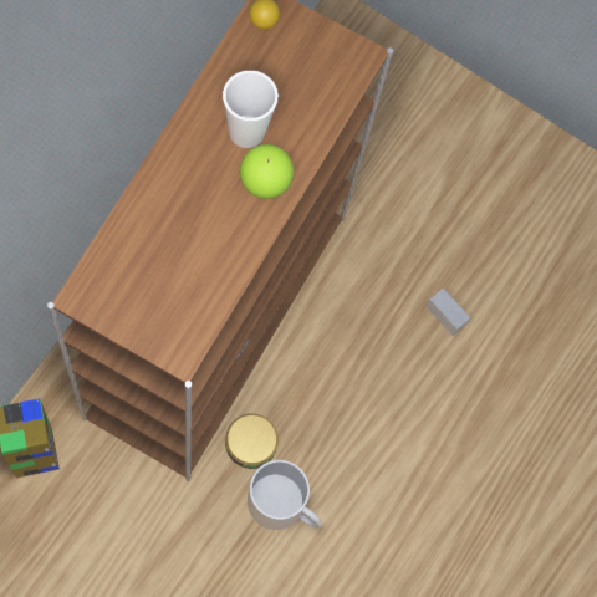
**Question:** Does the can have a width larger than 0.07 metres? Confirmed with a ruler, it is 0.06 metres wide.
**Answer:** no

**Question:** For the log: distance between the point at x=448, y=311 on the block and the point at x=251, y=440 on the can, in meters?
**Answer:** 0.28 metres

